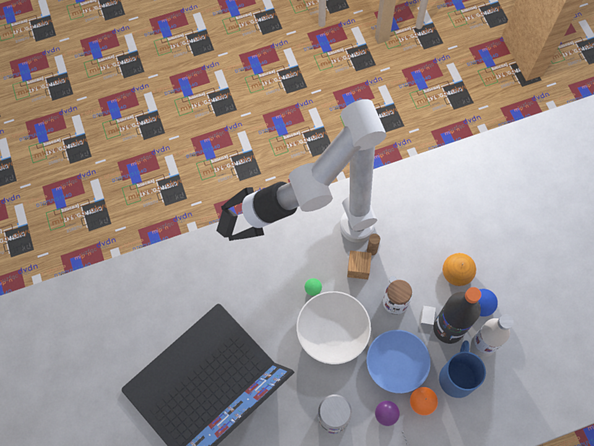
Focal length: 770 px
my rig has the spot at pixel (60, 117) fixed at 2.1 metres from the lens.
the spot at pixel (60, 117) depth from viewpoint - 2.1 metres
